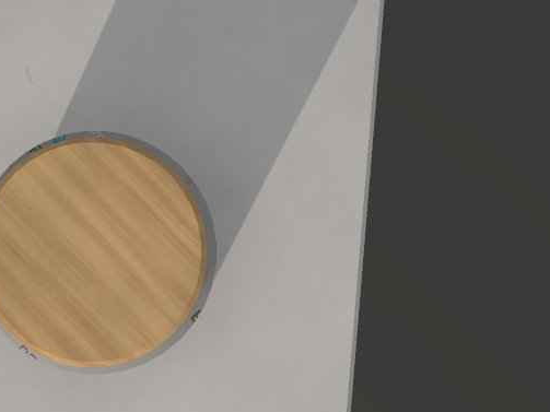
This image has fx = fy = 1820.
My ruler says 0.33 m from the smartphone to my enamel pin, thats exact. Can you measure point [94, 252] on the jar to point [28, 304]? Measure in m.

0.029 m

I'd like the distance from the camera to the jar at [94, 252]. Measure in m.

0.638 m

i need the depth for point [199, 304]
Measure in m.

0.657 m

